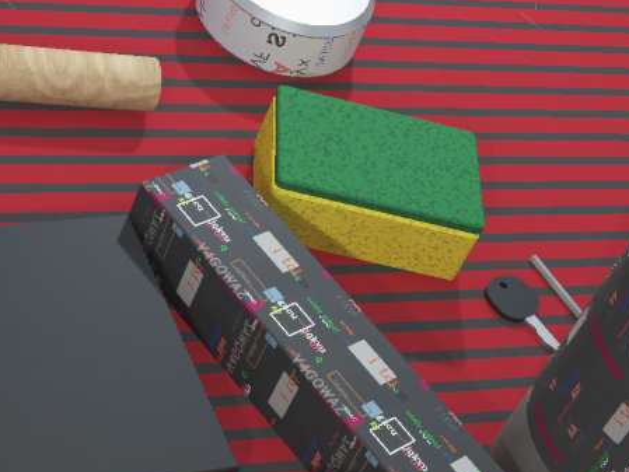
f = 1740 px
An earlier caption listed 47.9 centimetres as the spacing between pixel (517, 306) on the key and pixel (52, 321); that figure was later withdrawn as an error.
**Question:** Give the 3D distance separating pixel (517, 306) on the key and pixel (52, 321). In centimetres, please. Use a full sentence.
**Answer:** A straight line from pixel (517, 306) on the key to pixel (52, 321) would be 22.9 centimetres long.

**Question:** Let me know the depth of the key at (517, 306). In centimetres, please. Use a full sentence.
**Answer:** Along the camera's viewing axis, the key at (517, 306) is 79.3 centimetres out.

